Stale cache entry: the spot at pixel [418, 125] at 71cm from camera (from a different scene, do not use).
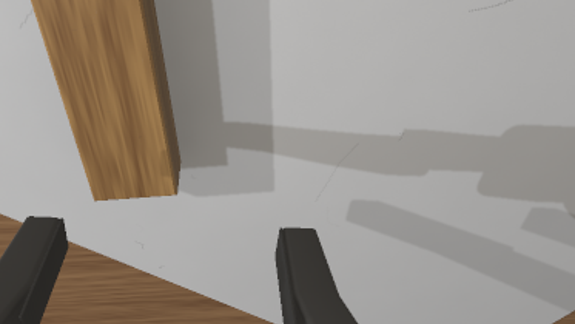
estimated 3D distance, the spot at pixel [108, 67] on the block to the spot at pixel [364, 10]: 8.8cm
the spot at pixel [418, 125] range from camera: 19.1cm
